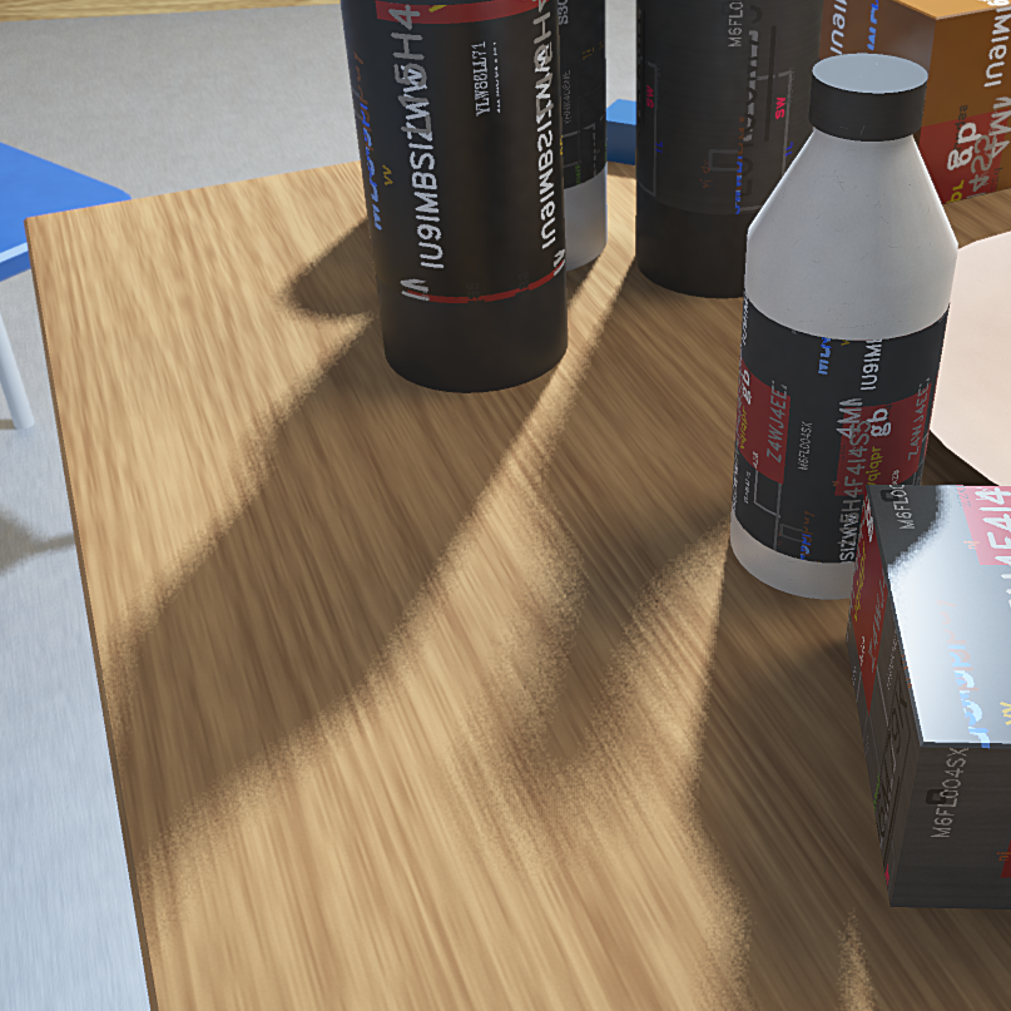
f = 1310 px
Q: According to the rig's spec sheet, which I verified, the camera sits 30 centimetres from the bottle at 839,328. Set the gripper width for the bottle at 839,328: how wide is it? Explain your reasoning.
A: Distance from the camera ≈ 30.0 cm (from the question)
Edges: (743, 310), (942, 341)
Span in pixels = √((942 − 743)² + (341 − 310)²) = 201 px
Real span = distance from the camera × span in pixels / focal length = 30.0 × 201 / 1310 = 4.6 cm
